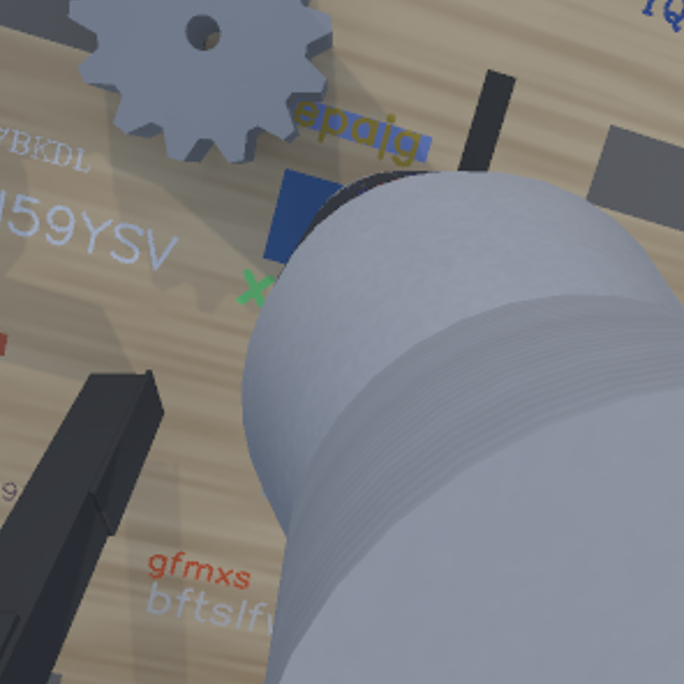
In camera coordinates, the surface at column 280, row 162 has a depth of 13.3 centimetres.
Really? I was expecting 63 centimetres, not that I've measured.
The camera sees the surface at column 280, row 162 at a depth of 13.3 centimetres.
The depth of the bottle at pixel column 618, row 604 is 1.9 centimetres.
